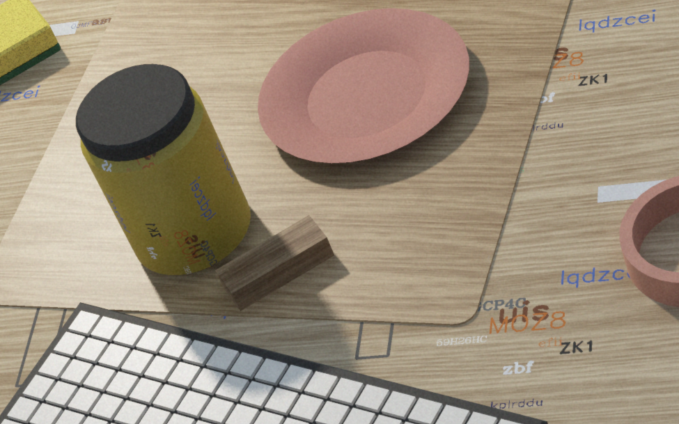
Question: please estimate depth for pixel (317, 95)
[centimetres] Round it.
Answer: 152cm, roughly.

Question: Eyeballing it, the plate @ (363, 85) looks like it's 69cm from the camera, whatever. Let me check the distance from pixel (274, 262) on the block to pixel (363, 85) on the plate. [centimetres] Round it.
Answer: 18cm or so.

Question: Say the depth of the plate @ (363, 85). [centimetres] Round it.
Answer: Close to 151cm.

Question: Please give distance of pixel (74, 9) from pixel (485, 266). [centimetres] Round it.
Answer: 48cm

